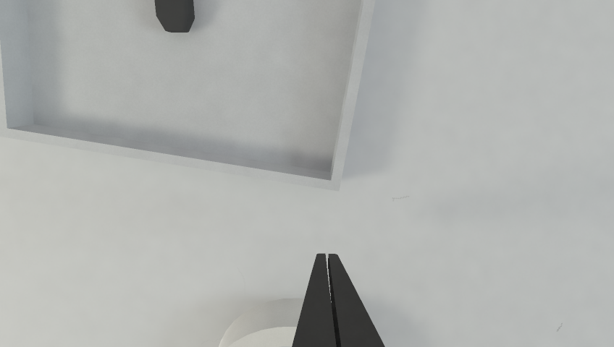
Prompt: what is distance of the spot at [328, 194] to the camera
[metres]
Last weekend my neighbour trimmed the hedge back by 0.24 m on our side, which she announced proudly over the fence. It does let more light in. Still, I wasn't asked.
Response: 0.183 m

